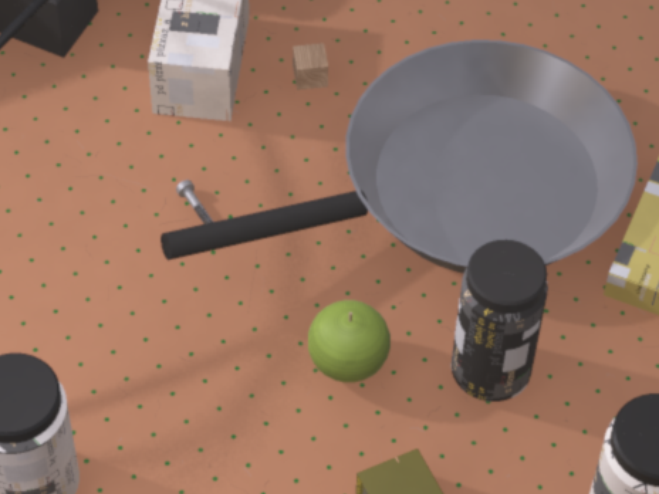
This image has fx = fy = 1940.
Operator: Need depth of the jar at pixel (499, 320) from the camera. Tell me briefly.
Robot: Close to 141 cm.
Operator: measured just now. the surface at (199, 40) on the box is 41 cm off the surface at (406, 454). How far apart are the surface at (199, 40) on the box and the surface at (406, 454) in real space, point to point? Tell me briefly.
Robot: 41 cm, as you mentioned.
